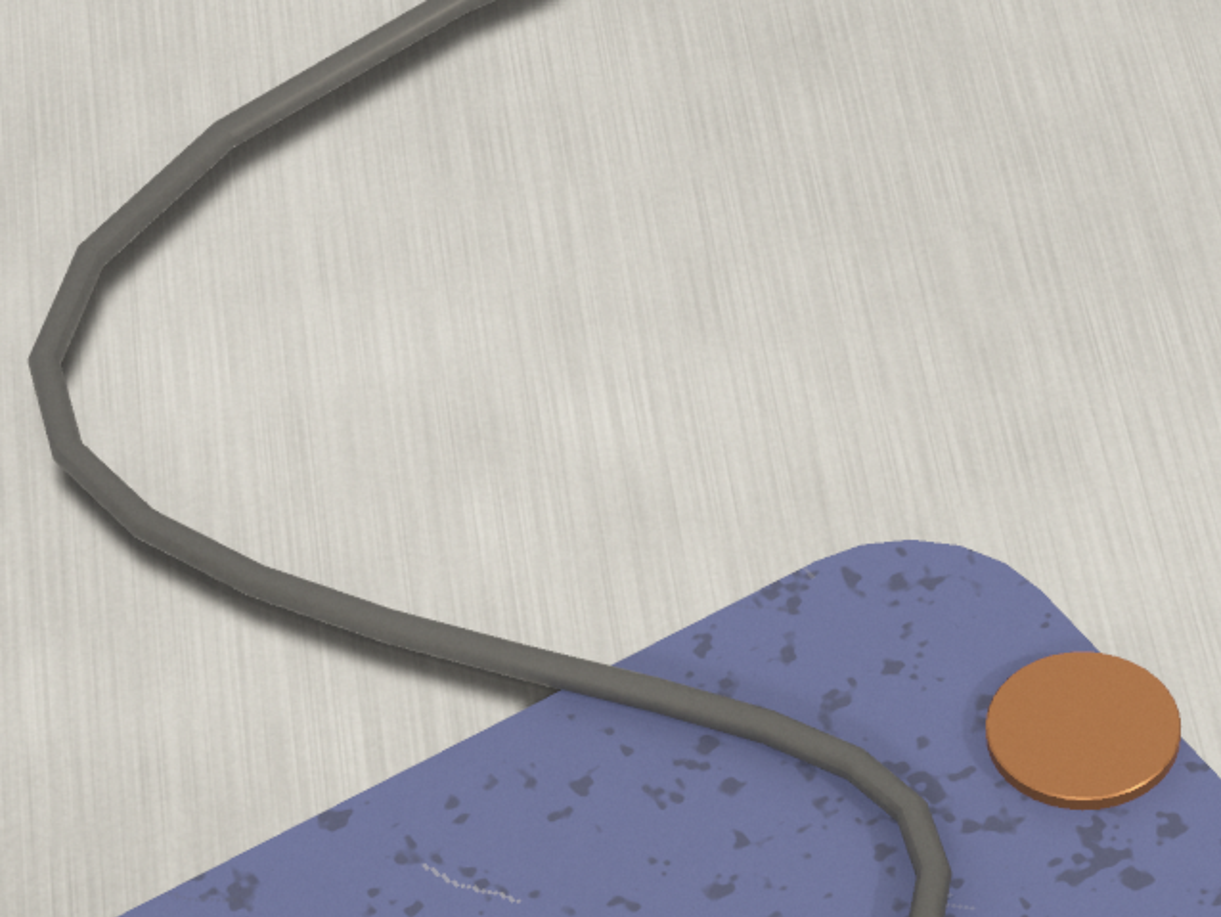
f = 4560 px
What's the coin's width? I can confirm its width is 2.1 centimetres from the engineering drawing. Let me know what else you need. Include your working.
Real size = 2.1 cm, as given
There's nothing to calculate: the width is 2.1 cm.
